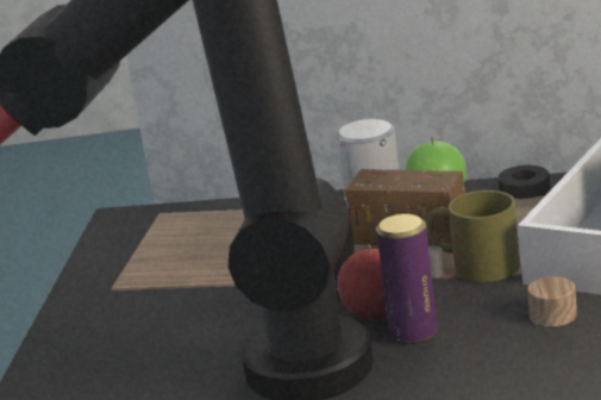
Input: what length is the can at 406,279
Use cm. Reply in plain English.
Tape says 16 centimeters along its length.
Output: Along its longest axis, the can at 406,279 measures 16 centimeters.
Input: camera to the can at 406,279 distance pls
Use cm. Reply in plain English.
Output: The depth at the can at 406,279 is 188 centimeters.
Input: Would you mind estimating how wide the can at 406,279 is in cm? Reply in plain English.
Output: The width of the can at 406,279 is 6 centimeters.
